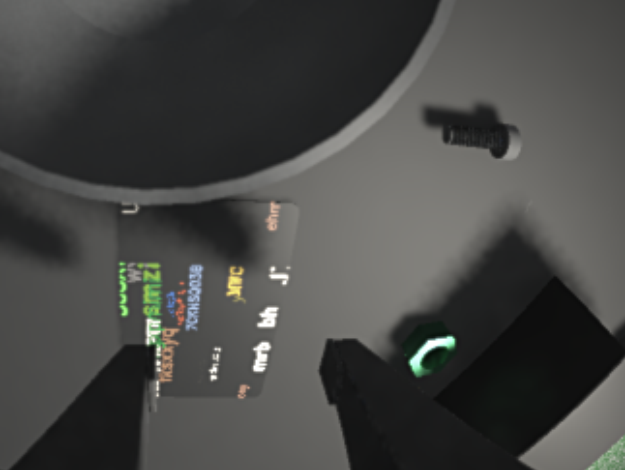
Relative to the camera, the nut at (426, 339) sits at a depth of 17.1 centimeters.
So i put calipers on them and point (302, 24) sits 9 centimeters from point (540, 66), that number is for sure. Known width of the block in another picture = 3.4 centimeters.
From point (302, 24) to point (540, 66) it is 9 centimeters.
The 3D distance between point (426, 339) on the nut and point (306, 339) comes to 4.7 centimeters.
